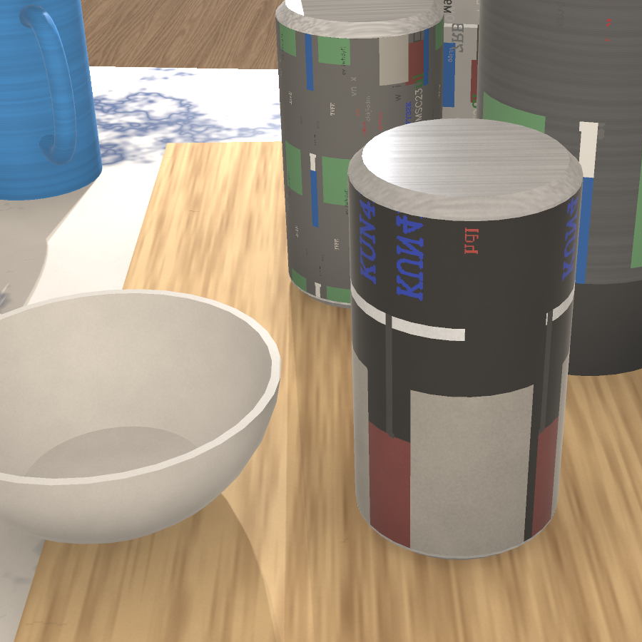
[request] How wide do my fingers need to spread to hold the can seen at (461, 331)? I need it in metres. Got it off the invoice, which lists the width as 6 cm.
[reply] 0.06
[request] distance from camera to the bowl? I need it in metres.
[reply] 0.408
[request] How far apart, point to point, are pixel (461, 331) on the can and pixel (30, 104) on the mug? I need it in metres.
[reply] 0.324
